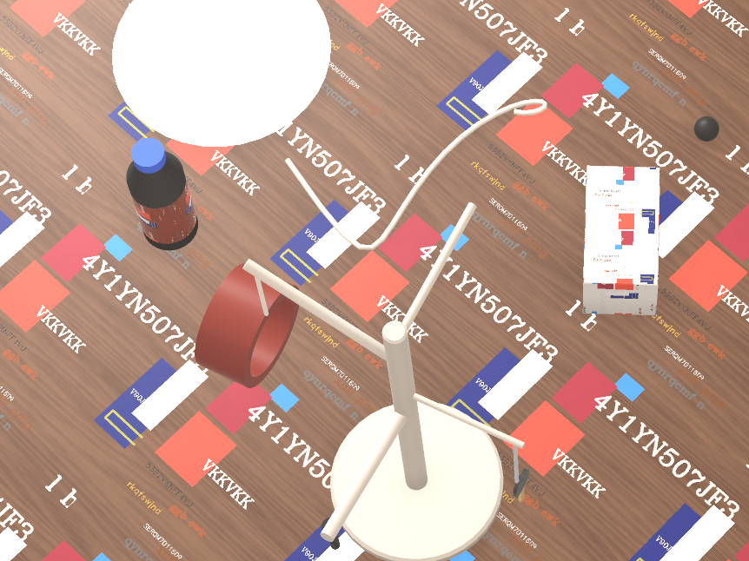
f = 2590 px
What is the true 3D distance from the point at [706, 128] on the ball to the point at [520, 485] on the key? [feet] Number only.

1.5

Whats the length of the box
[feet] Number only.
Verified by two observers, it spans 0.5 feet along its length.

0.5

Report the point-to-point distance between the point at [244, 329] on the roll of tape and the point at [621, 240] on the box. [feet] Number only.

1.5

